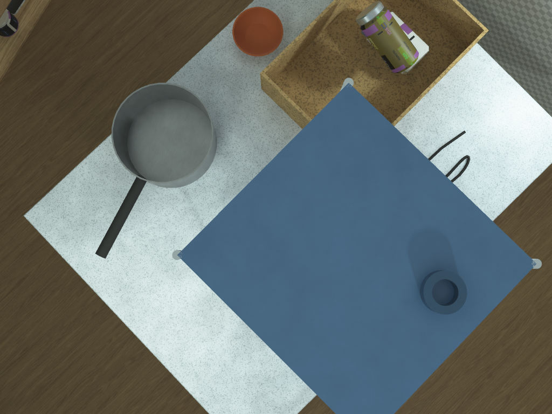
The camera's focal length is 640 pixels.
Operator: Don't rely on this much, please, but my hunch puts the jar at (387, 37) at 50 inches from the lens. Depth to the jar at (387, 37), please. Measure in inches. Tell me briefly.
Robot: About 48.7 inches.
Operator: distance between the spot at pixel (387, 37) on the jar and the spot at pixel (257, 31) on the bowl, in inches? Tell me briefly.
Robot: Looks like 11.8 inches.
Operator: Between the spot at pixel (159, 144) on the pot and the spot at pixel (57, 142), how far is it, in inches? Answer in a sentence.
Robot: I get 42.7 inches.
